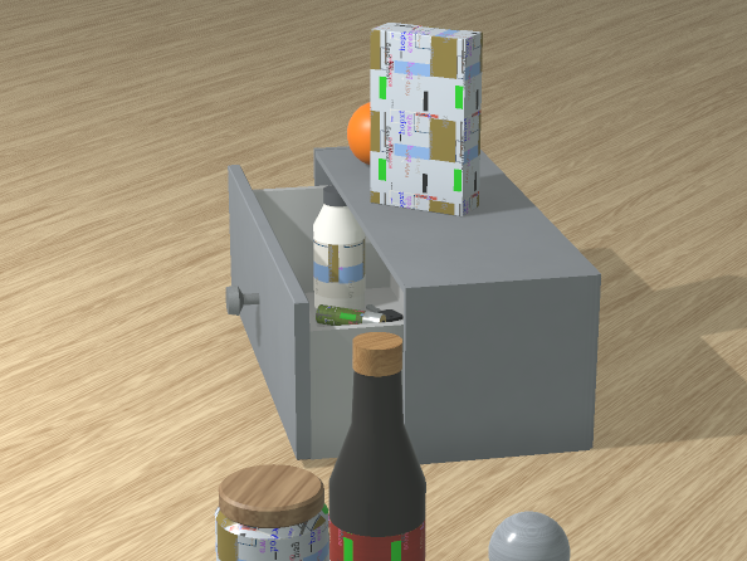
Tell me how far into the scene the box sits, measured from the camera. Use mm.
1606

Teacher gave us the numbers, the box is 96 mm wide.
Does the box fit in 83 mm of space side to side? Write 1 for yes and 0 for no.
0

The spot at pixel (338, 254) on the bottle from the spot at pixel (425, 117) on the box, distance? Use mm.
220

